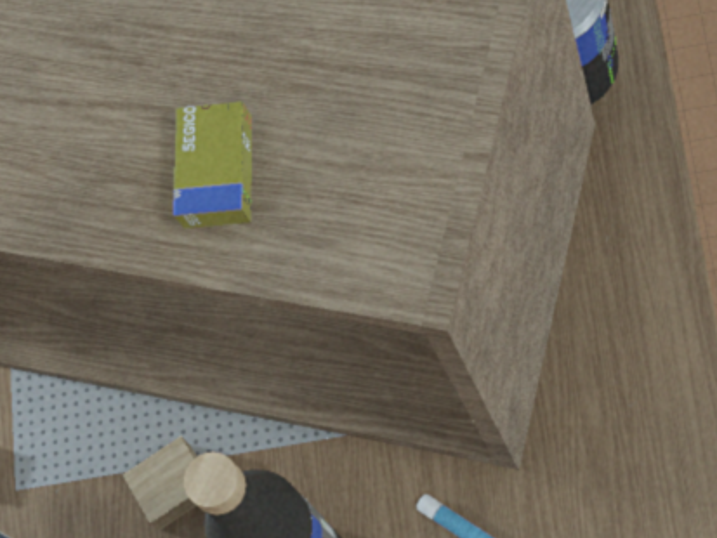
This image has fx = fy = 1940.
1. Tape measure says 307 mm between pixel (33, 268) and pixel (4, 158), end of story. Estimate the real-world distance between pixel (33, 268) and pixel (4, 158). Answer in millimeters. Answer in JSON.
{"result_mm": 307}
